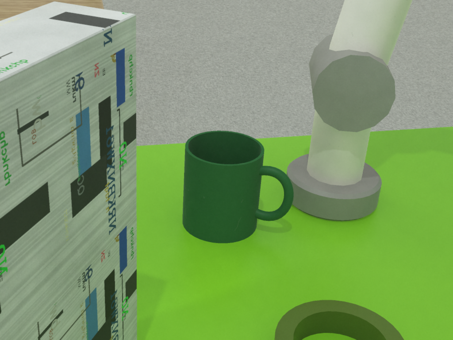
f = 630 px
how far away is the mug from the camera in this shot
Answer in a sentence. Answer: The camera is separated from the mug by 62.3 cm.
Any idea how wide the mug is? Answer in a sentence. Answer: The mug has a width of 11.2 cm.
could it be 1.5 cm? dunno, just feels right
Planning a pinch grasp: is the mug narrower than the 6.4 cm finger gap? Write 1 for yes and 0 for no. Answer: 0
